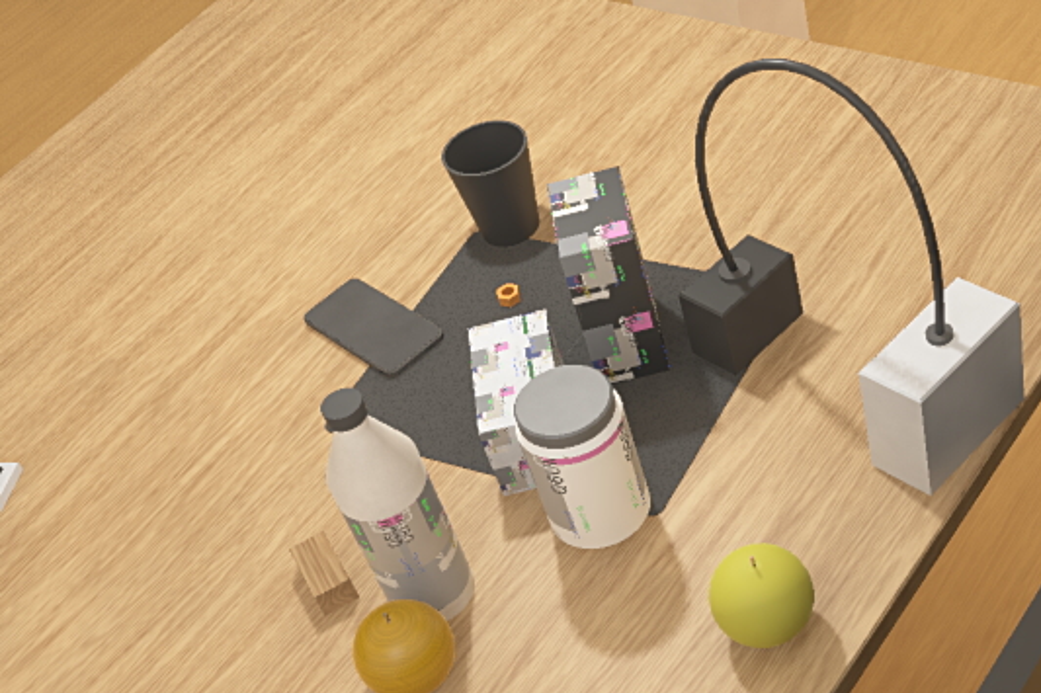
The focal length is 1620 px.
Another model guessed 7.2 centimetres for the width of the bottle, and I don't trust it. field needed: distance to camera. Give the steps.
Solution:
True size ≈ 6.6 cm
Opposite edges: (349, 526), (432, 485)
Size in pixels = sqrt((432 - 349)^2 + (526 - 485)^2) = 93 px
Distance = focal length * true size / size in pixels = 1620 * 6.6 / 93 = 115.0 cm
